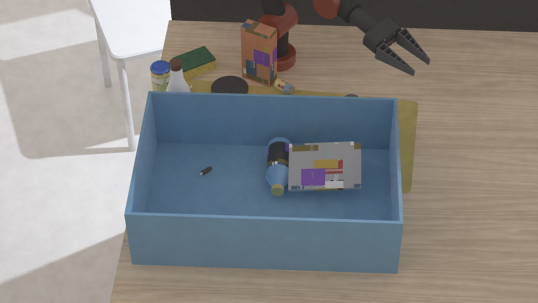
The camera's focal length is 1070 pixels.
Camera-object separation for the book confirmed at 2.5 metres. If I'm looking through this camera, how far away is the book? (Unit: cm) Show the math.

Depth ≈ 250.0 cm (given)
So the depth is 250.0 cm.
